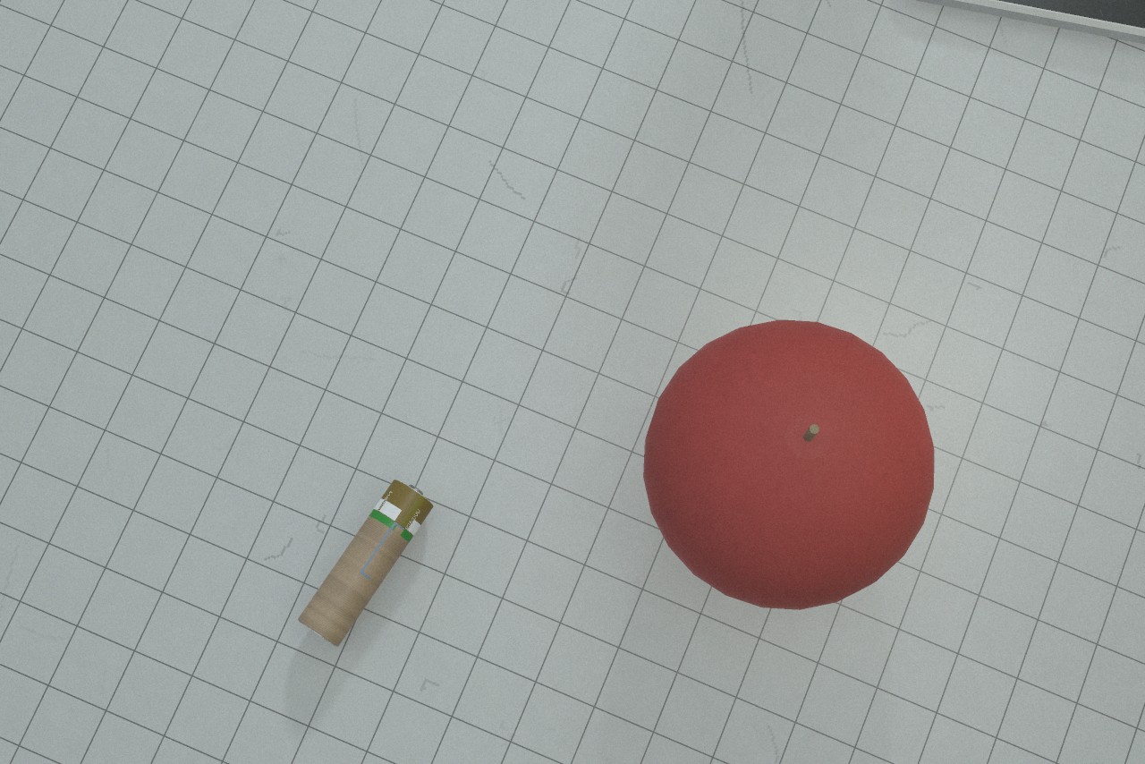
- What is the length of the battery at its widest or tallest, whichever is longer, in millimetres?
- 51 millimeters
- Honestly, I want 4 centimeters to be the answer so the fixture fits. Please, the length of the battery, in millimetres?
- 51 millimeters
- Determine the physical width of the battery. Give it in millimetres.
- 14 millimeters
